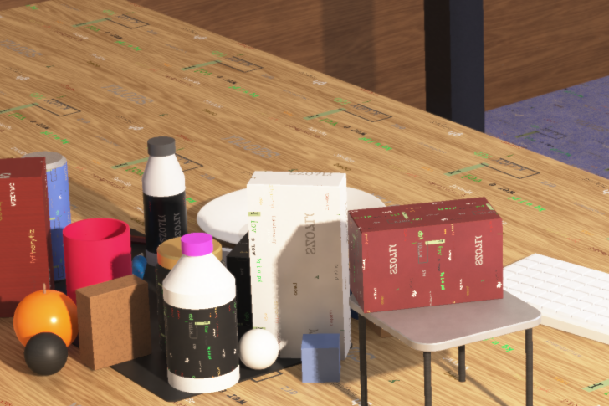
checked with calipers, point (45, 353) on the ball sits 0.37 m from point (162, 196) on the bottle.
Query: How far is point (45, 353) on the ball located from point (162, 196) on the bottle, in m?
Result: 0.37
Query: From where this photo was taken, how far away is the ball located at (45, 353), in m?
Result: 2.98
